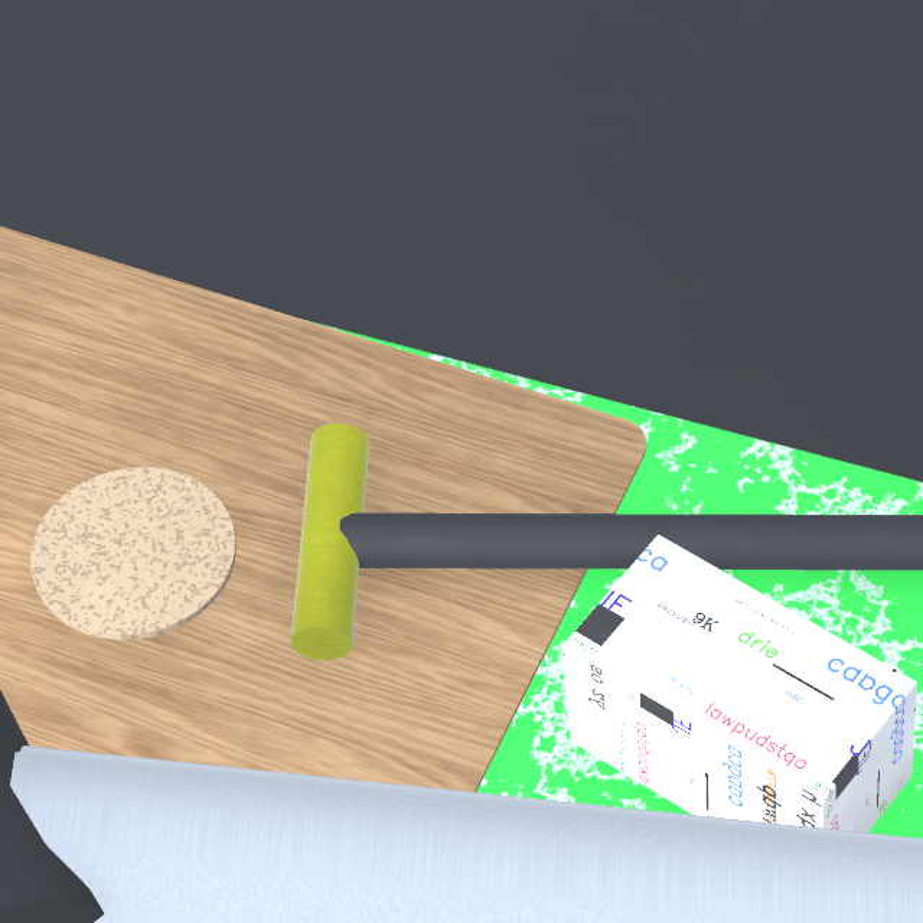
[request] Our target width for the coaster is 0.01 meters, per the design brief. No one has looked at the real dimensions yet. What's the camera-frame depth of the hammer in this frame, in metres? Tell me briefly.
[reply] Around 1.58 meters.
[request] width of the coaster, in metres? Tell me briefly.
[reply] I'd estimate 0.09 meters.
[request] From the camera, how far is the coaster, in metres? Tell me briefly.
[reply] Roughly 1.61 meters from the viewpoint.
